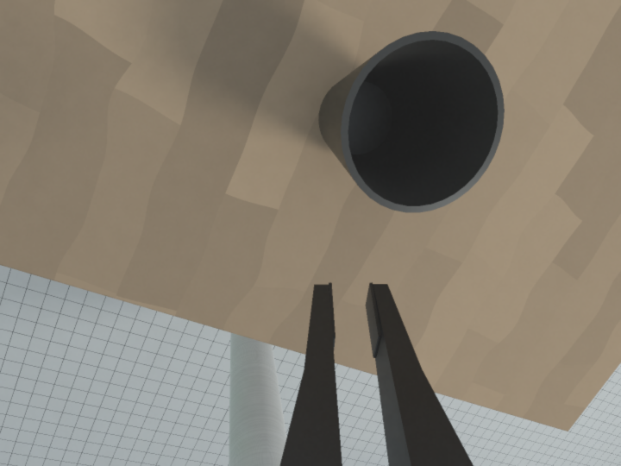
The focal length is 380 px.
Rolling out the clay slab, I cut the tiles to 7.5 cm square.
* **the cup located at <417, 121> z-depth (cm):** 21.6
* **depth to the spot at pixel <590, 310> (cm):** 33.6
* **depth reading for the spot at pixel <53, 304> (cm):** 95.8
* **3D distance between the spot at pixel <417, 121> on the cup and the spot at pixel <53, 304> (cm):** 106
